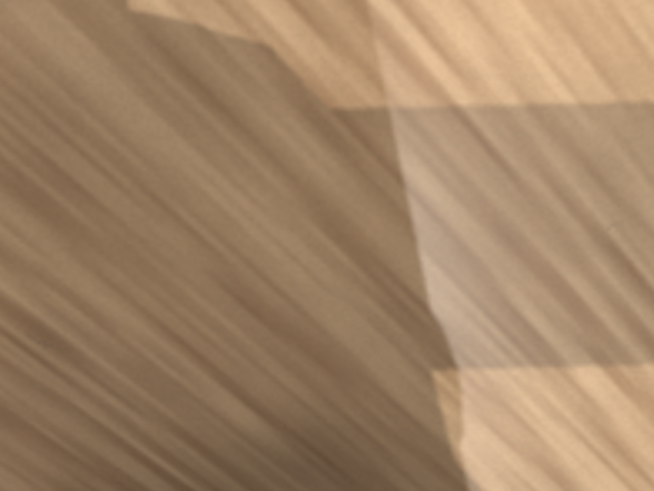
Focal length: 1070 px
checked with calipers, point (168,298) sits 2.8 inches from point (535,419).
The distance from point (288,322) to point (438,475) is 1.9 inches.
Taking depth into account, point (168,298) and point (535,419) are 2.8 inches apart.
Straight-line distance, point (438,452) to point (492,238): 1.8 inches.
